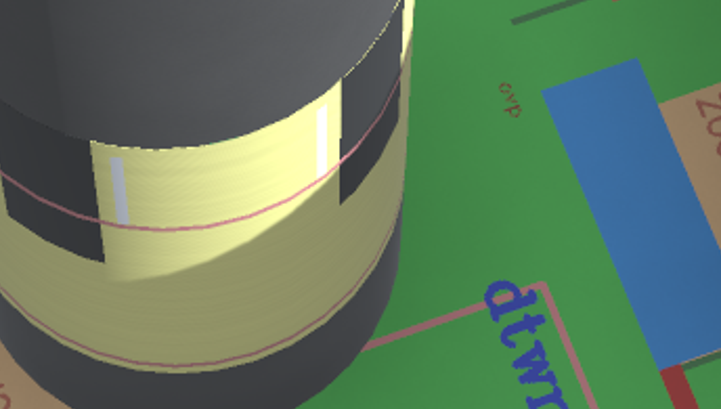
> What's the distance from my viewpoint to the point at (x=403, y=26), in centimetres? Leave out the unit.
76.3
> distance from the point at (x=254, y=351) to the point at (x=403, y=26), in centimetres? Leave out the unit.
10
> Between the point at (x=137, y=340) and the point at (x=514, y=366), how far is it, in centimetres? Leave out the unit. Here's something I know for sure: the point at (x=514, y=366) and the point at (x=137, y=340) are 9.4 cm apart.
9.4
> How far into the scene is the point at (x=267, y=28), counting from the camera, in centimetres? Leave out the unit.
69.7
